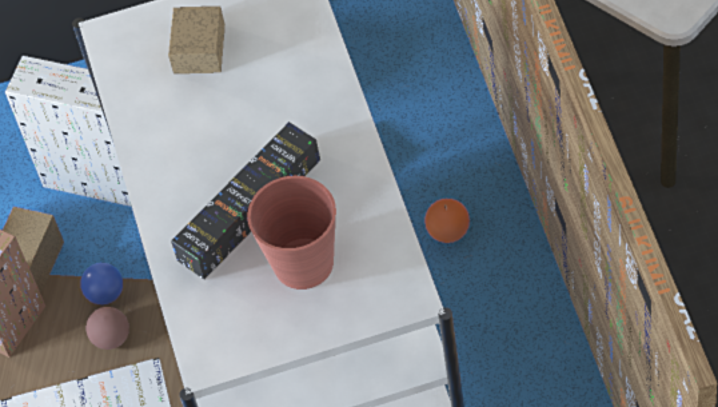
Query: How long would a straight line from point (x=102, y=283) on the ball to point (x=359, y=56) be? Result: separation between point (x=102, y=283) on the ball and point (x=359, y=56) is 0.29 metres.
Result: 0.29 metres.
